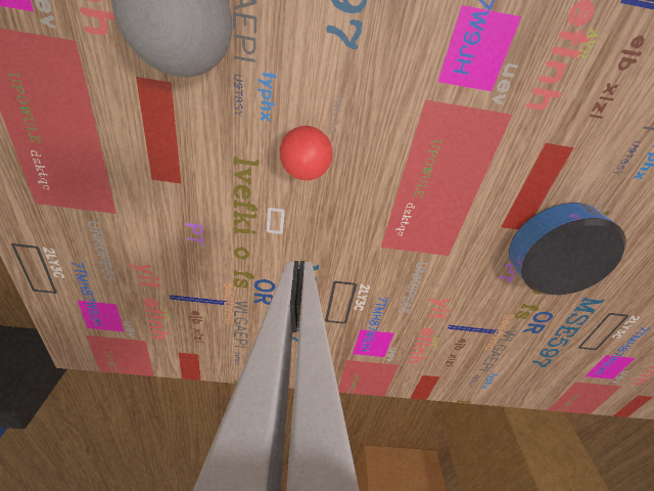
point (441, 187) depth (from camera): 0.296 meters
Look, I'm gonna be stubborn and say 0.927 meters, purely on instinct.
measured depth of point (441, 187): 0.296 meters
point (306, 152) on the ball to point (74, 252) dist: 0.262 meters
